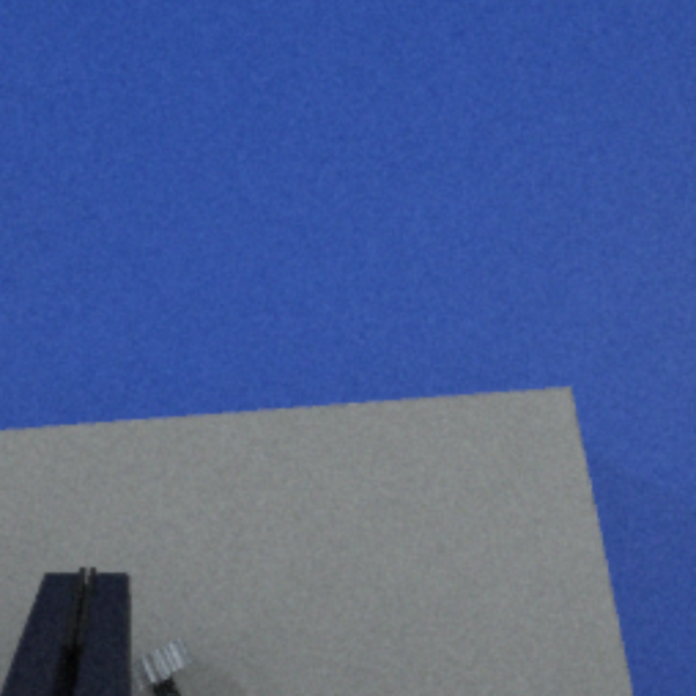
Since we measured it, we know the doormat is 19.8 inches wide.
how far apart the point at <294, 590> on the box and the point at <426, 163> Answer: roughly 4.8 inches
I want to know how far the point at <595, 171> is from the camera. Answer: I'd say 9.4 inches.
